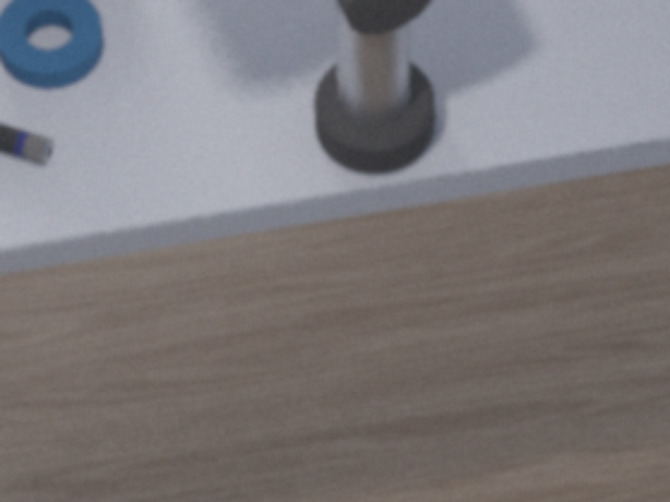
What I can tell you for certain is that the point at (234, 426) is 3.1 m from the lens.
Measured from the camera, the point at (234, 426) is 3.1 m away.
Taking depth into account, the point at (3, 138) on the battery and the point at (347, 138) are 0.2 m apart.
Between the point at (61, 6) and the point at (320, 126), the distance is 0.18 m.
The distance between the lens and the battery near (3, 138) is 2.57 m.
